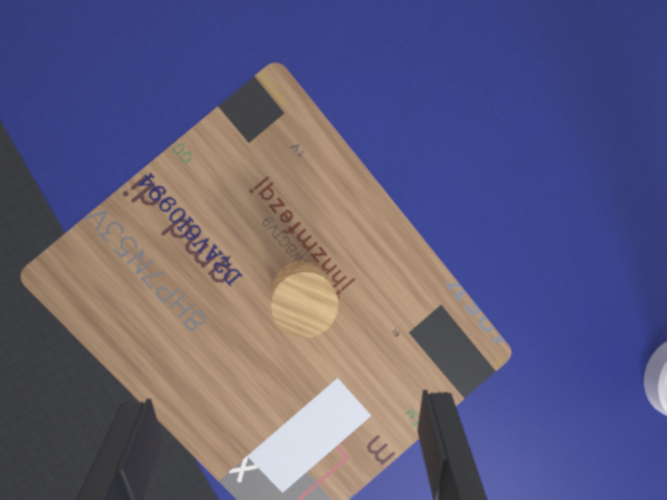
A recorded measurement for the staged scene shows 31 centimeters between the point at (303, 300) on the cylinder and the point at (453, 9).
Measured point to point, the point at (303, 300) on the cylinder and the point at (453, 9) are 31 centimeters apart.
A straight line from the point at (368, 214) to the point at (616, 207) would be 26.1 centimeters long.
